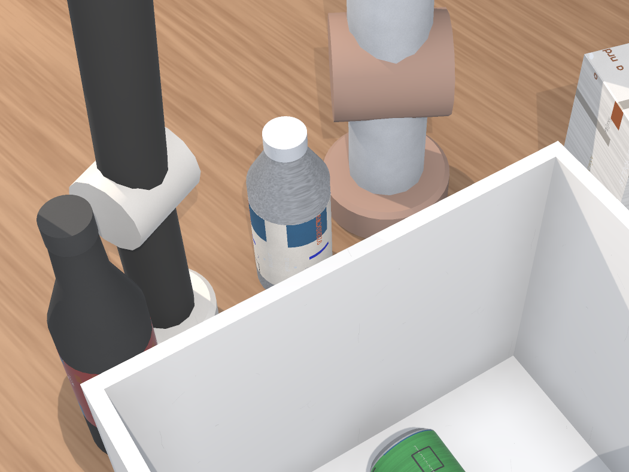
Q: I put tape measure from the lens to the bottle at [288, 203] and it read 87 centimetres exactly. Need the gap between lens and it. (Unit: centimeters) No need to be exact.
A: 87 centimetres
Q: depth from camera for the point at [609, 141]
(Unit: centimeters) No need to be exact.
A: Approximately 81 centimetres
